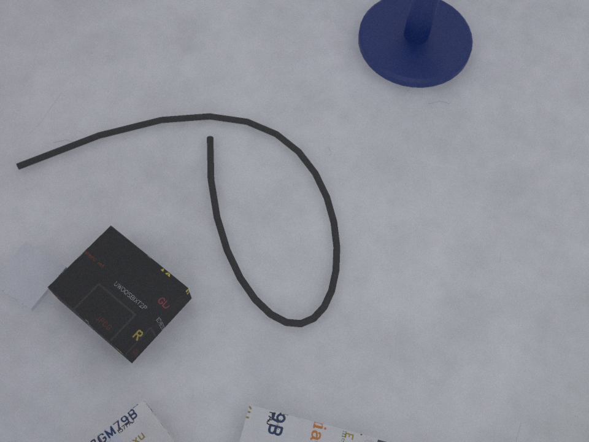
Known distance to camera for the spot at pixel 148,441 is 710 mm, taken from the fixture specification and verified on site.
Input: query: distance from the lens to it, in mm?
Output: 710 mm
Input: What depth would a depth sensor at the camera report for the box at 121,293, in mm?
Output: 779 mm
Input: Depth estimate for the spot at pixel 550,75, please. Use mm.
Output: 971 mm
